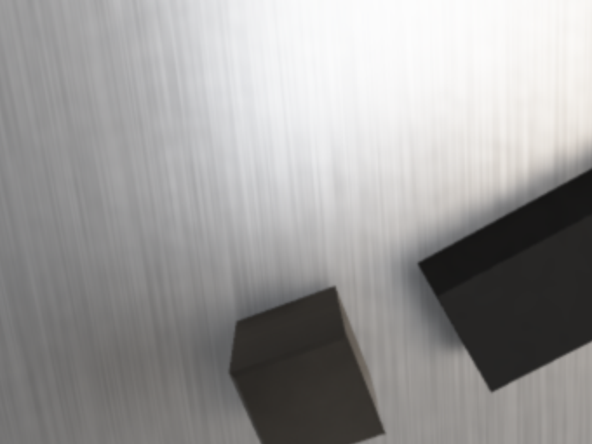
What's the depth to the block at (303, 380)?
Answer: 20.2 cm
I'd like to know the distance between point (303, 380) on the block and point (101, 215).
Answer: 9 cm
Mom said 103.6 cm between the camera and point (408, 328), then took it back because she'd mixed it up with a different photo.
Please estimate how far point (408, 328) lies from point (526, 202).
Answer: 6.3 cm
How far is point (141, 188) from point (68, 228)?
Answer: 3 cm
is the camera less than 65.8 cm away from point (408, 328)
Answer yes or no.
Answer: Yes
